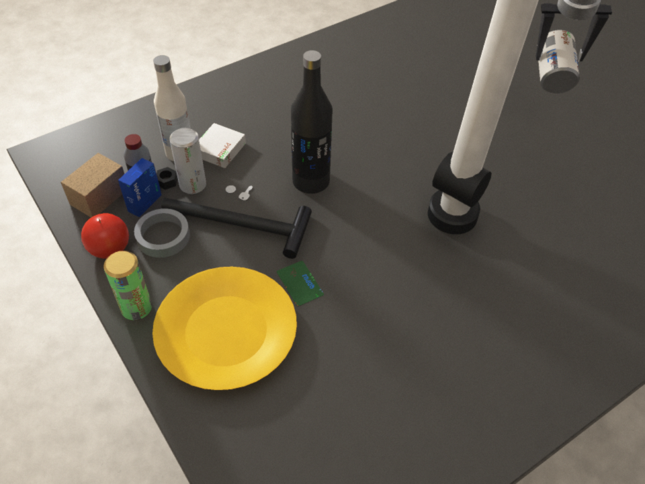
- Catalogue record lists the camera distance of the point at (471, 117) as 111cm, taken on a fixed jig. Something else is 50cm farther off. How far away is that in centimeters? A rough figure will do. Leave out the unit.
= 161
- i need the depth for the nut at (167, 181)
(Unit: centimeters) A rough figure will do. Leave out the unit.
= 133
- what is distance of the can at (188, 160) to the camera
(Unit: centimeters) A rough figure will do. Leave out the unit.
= 126
